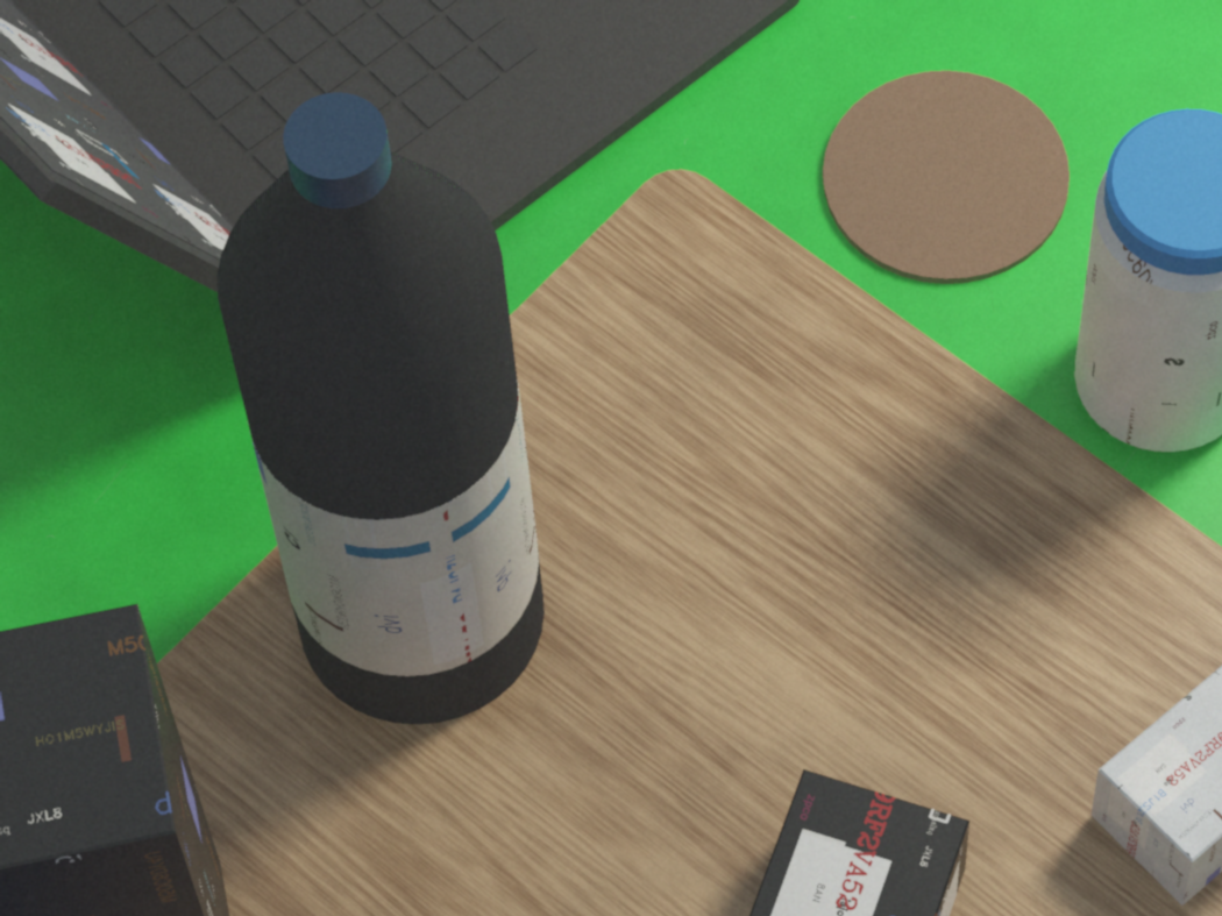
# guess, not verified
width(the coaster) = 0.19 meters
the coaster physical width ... 0.09 meters
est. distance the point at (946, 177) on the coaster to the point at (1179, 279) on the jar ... 0.18 meters
